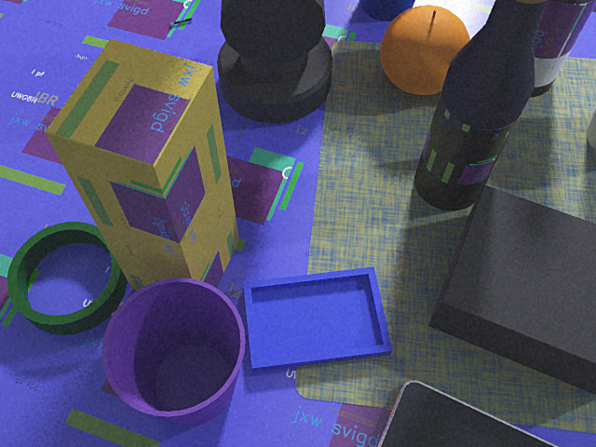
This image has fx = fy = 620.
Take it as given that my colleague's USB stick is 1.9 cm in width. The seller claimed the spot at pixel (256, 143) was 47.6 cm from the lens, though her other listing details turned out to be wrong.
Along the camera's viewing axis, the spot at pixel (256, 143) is 58.1 cm out.
